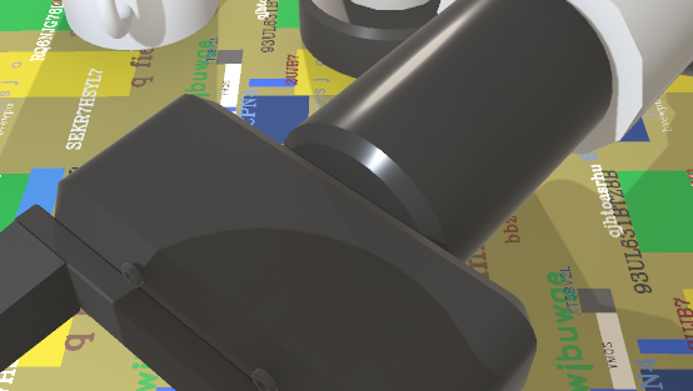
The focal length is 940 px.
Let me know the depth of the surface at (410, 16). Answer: 0.485 metres.
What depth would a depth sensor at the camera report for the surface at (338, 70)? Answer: 0.503 metres.
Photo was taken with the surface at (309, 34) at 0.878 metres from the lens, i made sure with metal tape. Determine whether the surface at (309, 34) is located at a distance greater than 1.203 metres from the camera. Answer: No.
